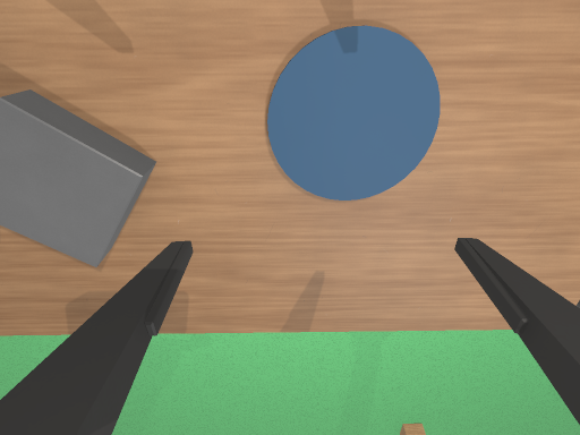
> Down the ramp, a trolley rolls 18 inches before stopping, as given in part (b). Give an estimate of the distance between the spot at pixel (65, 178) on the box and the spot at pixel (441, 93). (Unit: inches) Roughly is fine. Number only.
8
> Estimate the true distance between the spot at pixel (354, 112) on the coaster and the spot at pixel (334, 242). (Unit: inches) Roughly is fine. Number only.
3
